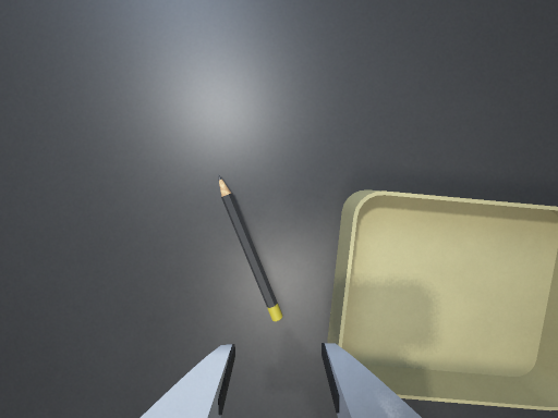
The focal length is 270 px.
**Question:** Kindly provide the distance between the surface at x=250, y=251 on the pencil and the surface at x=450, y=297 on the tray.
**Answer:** Somewhere around 18.5 centimeters.

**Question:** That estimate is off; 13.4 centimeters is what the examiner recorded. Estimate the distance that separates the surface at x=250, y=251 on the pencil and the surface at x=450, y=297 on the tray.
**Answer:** 13.4 centimeters

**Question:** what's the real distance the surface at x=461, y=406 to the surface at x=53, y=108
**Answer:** I get 33.2 centimeters.

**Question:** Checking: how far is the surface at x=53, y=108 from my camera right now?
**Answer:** 16.5 centimeters from the camera.

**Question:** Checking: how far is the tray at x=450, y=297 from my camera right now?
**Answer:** It's 17.5 centimeters away.

